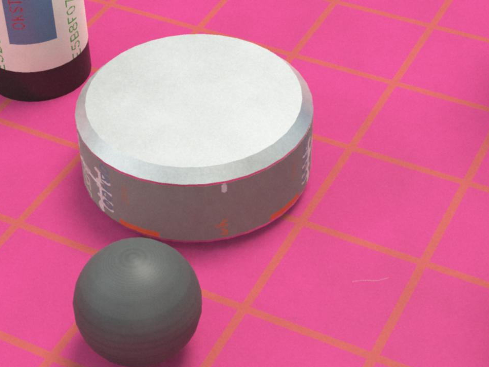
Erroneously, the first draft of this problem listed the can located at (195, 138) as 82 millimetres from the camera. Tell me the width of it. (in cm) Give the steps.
Depth ≈ 38.8 cm
Opposite edges: (79, 142), (312, 134)
Apparent size = √((312 − 79)² + (142 − 134)²) = 233 px
Focal length ≈ 1120 px
Actual size = depth × apparent size / focal length = 38.8 × 233 / 1120 = 8.1 cm
